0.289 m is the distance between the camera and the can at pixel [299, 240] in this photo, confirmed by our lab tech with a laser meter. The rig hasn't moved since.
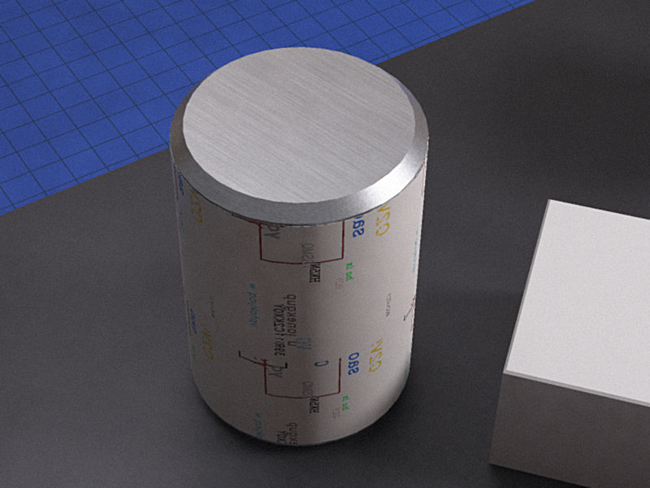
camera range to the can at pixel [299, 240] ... 0.289 m
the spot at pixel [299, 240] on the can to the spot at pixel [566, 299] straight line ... 0.075 m
